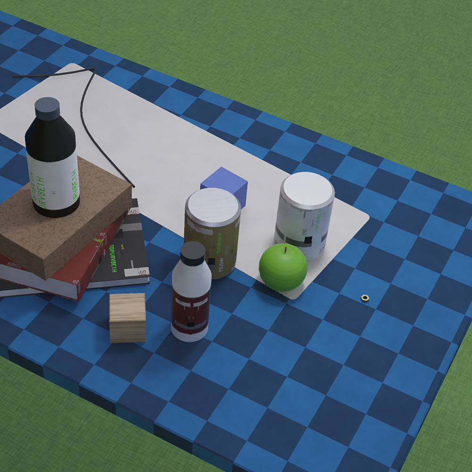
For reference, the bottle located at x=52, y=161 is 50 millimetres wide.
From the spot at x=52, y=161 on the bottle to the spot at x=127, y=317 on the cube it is 176 millimetres.
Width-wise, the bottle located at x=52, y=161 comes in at 50 millimetres.
